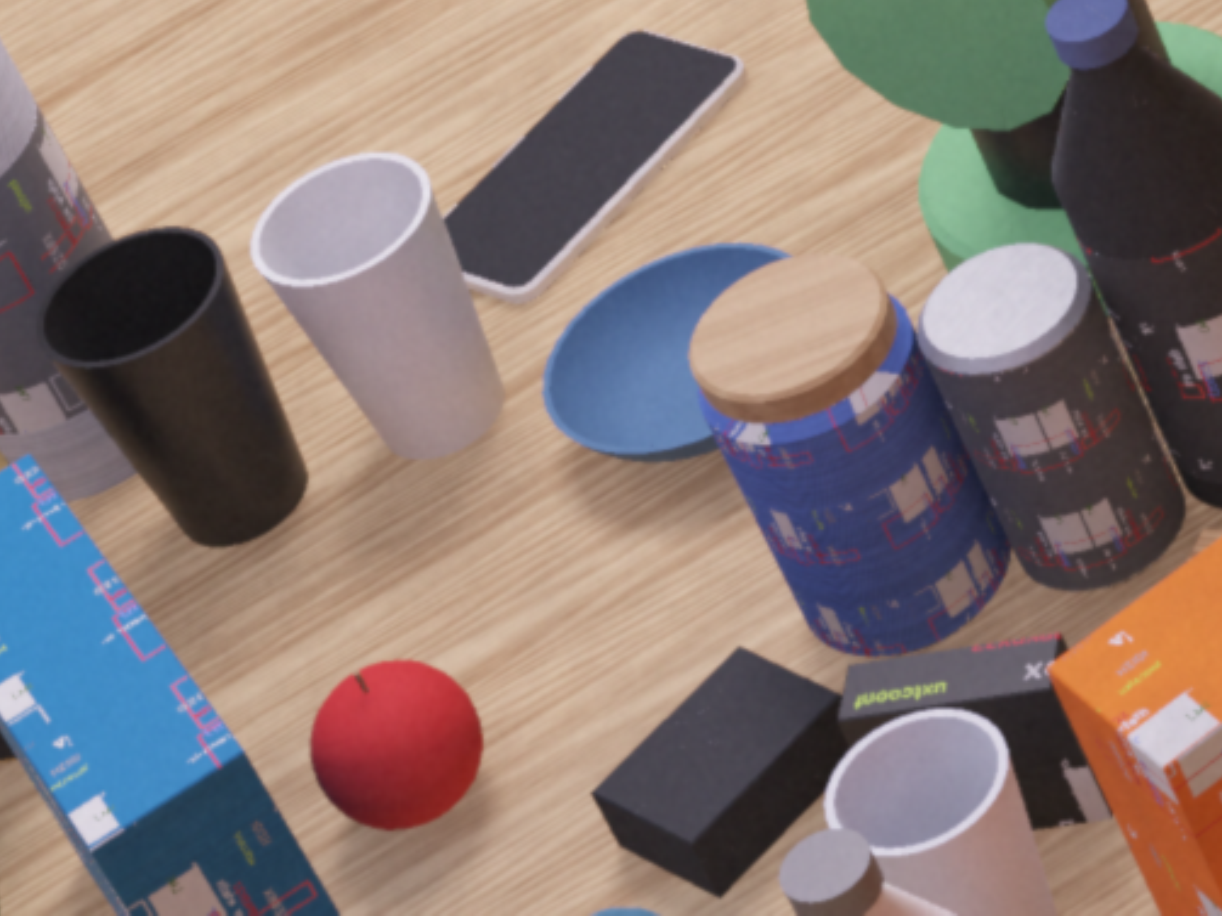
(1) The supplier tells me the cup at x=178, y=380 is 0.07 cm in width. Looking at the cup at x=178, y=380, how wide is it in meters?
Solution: Roughly 0.07 metres. The 0.07 cm figure must have the wrong number or unit.
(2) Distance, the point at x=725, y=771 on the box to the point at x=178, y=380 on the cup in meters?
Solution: 0.31 metres
